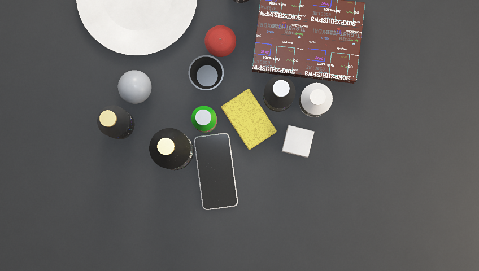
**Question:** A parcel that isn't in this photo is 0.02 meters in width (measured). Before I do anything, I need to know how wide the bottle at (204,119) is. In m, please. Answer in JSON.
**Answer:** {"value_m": 0.05}

